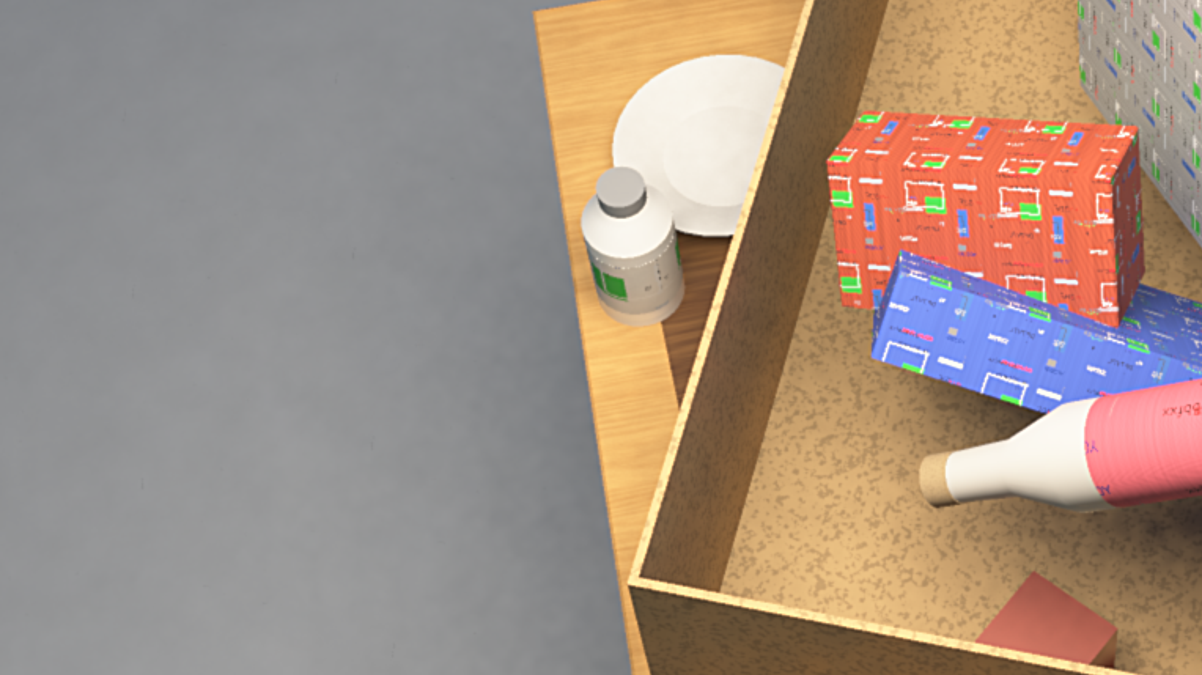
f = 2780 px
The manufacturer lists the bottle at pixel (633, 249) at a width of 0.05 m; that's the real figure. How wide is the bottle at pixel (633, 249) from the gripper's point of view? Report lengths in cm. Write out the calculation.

Real size = 5.0 cm (as stated)
So the width is 5.0 cm.
